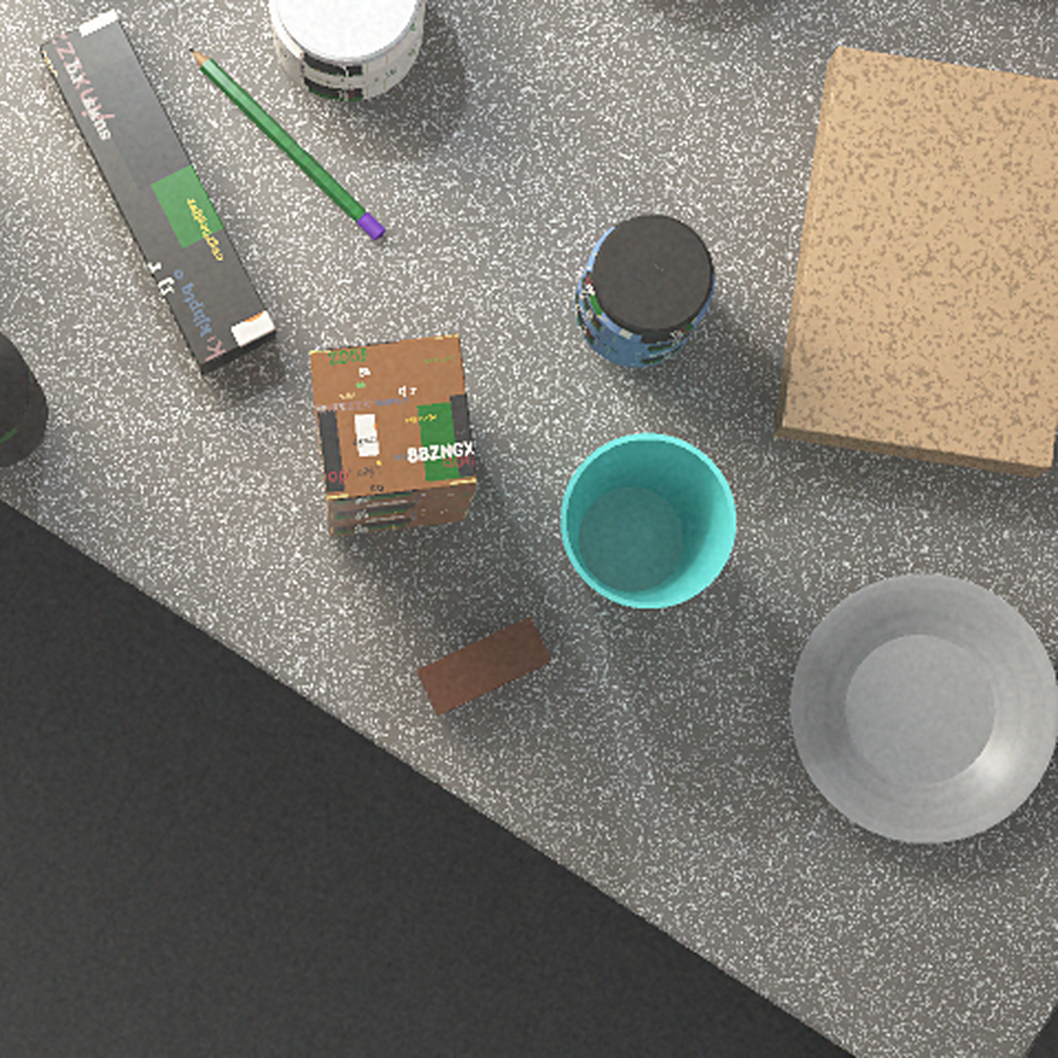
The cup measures 0.09 metres across.
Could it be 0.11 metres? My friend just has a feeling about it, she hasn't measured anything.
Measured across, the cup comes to 0.09 metres.
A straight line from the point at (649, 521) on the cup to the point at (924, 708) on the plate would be 0.18 metres long.
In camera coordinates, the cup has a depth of 1.98 metres.
